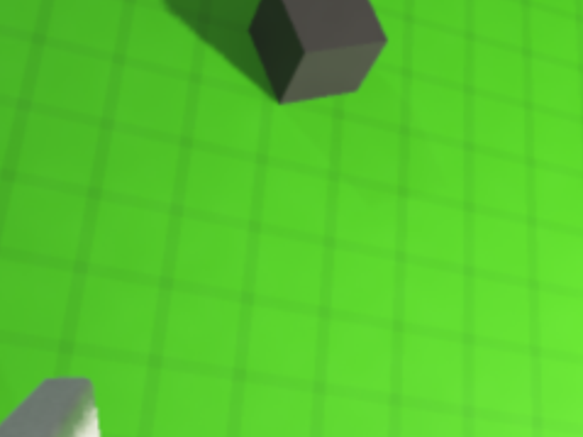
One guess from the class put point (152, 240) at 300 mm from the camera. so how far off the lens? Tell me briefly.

Around 283 mm.

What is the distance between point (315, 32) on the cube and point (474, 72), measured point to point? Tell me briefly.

The distance is about 75 mm.

